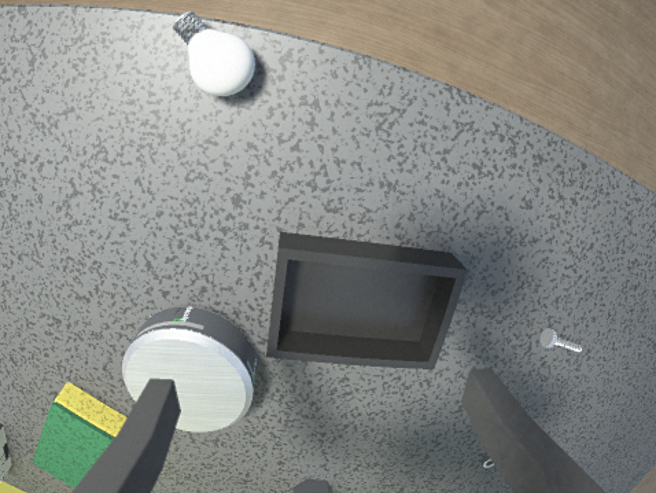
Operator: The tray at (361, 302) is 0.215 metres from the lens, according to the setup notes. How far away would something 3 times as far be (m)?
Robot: 0.645 metres
